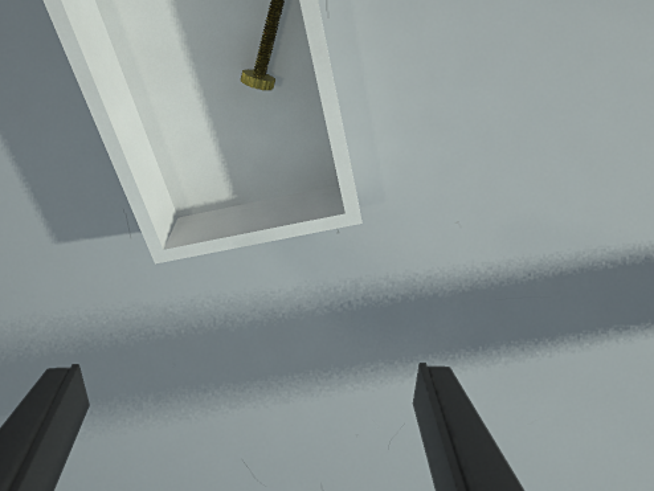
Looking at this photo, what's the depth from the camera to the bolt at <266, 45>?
Approximately 208 mm

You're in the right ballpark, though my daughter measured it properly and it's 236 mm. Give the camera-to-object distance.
236 mm

